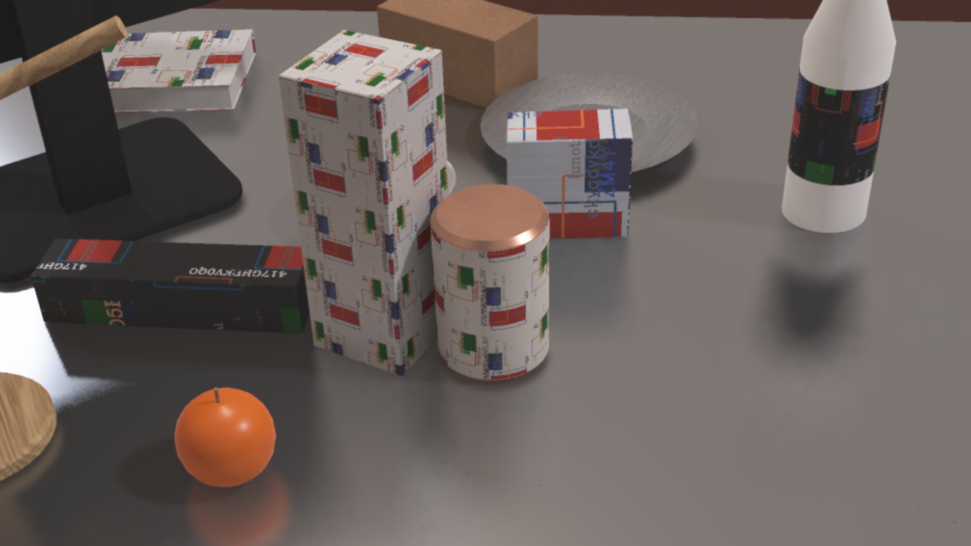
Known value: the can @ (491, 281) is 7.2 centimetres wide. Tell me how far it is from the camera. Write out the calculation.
True size ≈ 7.2 cm, as given
Edges: (434, 283), (548, 283)
Size in pixels = 548 - 434 = 114 px
Focal length ≈ 1330 px
Distance = focal length × true size / size in pixels = 1330 × 7.2 / 114 = 84.0 cm
